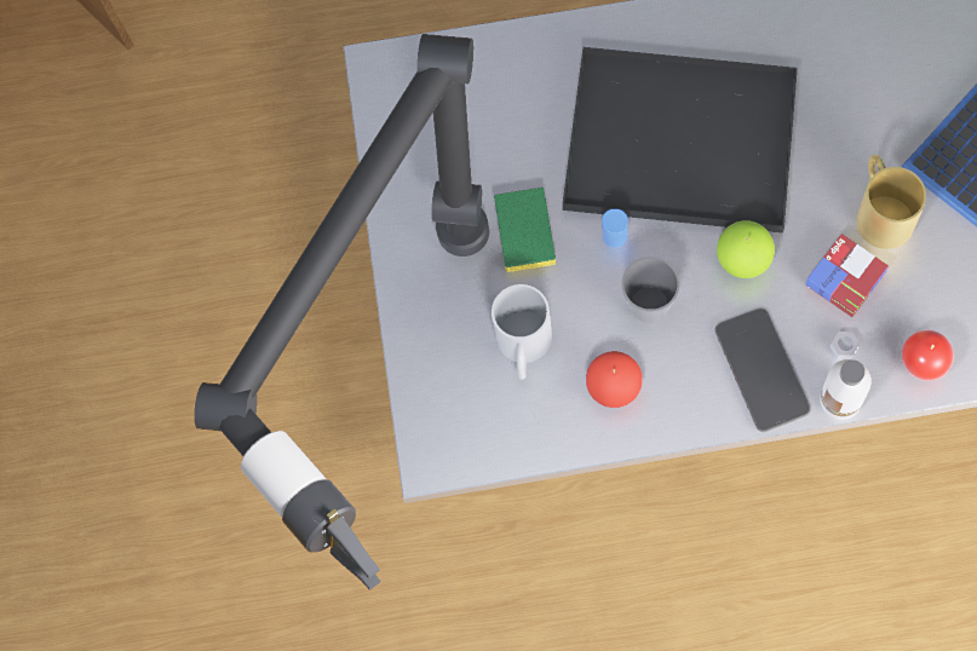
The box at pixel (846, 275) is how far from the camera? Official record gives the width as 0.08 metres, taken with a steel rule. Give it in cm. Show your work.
Physical size = 8.0 cm (as stated)
Endpoints: (822, 258), (871, 292)
Apparent size = √((871 − 822)² + (292 − 258)²) = 60 px
Focal length ≈ 1780 px
Depth = focal length × physical size ÷ apparent size = 1780 × 8.0 ÷ 60 = 237.3 cm
